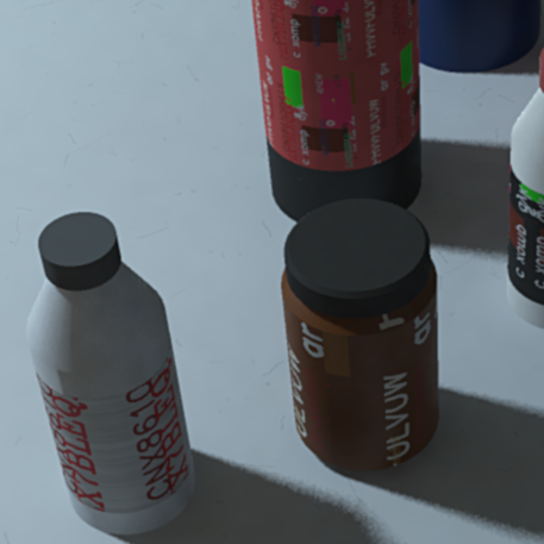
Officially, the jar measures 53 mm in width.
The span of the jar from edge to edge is 53 mm.
